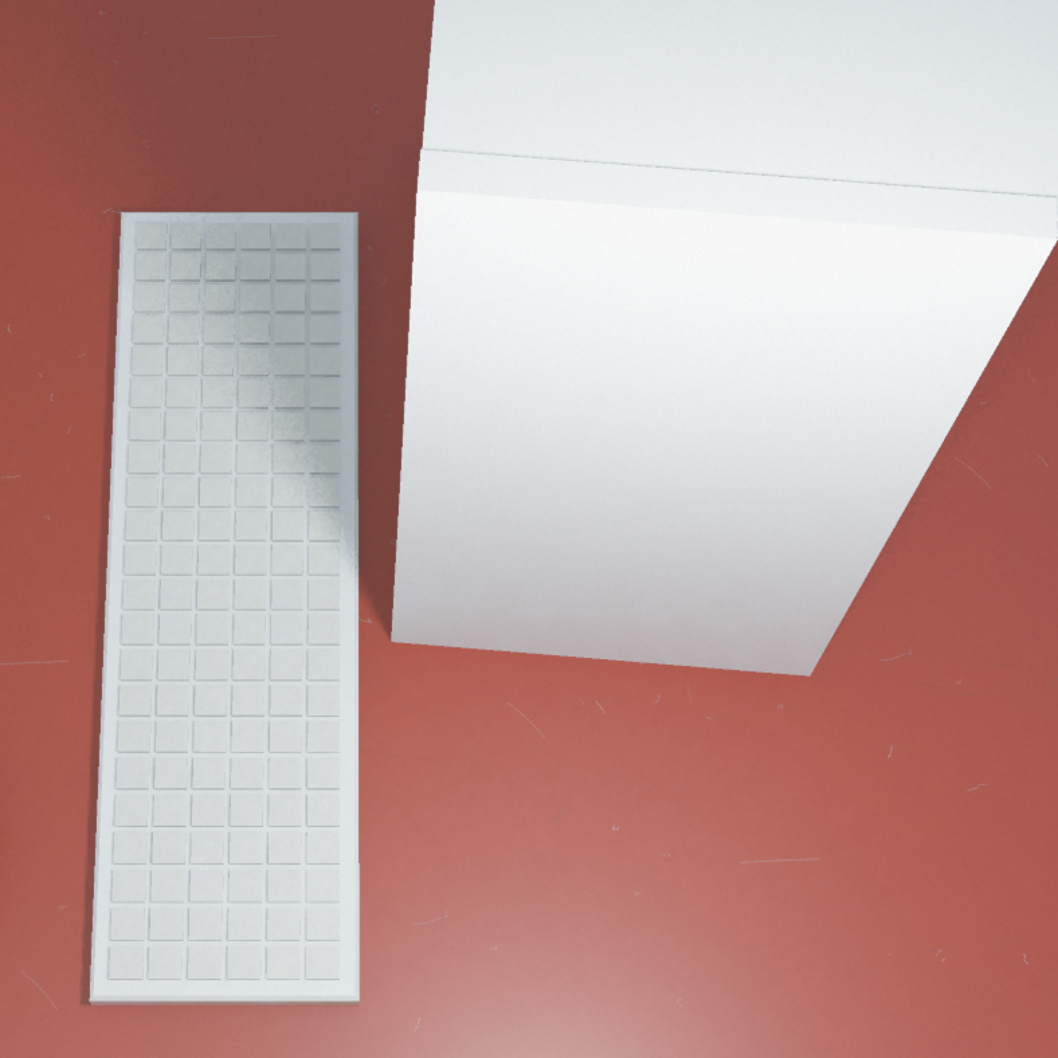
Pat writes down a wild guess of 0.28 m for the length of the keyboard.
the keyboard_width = 0.13 m
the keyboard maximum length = 0.43 m
